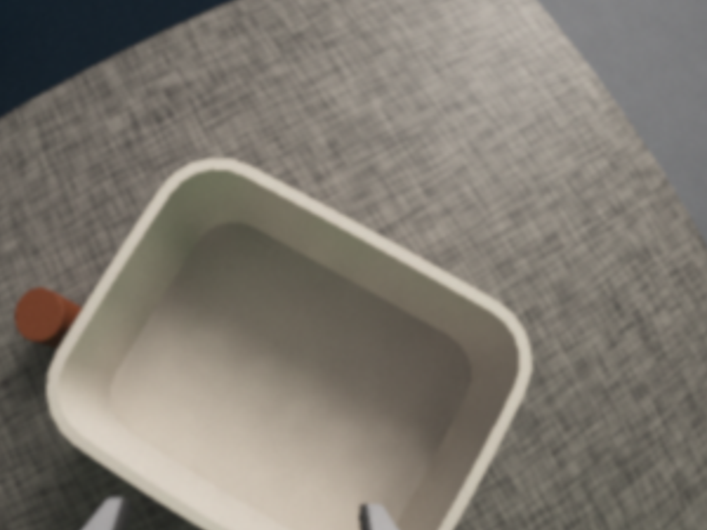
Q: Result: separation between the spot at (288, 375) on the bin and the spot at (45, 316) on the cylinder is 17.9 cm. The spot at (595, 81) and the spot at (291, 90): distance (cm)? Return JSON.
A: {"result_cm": 28.7}
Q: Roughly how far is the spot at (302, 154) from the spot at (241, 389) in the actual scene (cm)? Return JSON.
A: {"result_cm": 19.3}
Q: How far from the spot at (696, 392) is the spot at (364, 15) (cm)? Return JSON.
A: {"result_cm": 44.7}
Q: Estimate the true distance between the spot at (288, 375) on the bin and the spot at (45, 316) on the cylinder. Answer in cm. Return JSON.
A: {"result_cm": 17.9}
